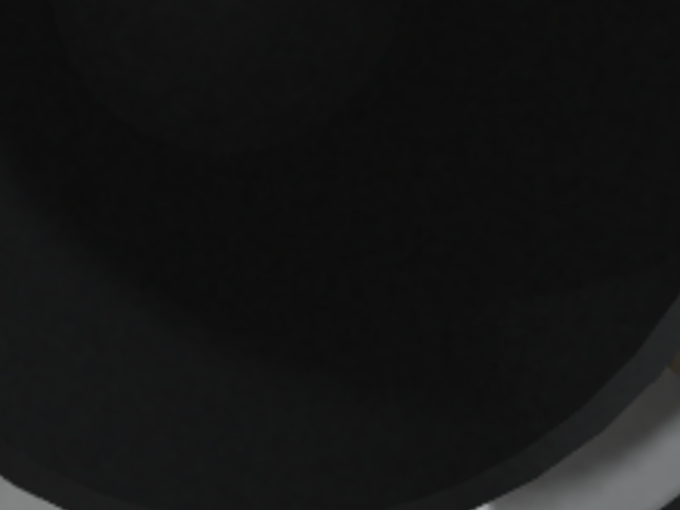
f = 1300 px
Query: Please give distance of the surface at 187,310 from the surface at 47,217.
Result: 1.9 cm
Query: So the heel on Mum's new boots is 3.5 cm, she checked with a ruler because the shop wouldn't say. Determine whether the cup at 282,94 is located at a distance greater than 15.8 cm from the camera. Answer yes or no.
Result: yes
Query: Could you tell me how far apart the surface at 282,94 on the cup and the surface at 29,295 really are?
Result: 6.8 cm
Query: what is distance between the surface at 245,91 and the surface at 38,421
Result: 8.3 cm
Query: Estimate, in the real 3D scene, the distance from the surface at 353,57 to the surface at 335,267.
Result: 4.4 cm
